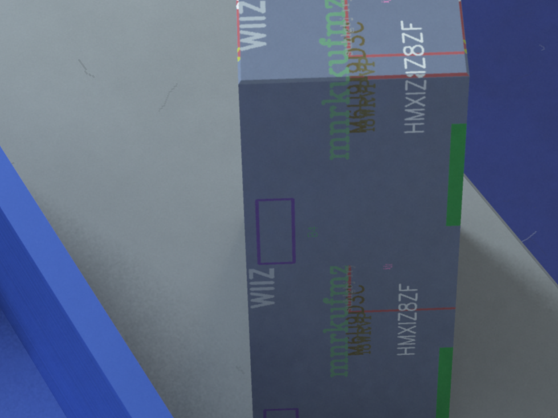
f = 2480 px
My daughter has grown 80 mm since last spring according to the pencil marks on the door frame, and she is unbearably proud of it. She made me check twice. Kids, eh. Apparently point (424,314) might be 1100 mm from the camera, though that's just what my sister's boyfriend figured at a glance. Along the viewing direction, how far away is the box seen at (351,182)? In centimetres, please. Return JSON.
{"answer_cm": 71.8}

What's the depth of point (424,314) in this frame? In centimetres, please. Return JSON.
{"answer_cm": 76.7}

